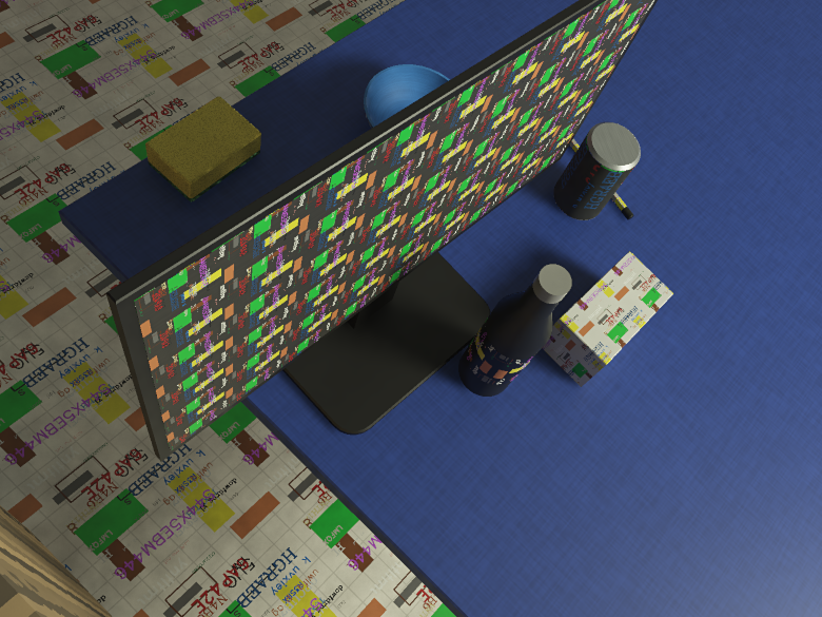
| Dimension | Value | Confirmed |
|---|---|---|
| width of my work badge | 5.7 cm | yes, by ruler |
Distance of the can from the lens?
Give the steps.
Real span ≈ 6.3 cm
Endpoints: (573, 156), (619, 186)
Apparent span = sqrt((619 - 573)^2 + (186 - 156)^2) = 55 px
Focal length ≈ 840 px
Distance from the camera = focal length * real span / apparent span = 840 * 6.3 / 55 = 96.2 cm
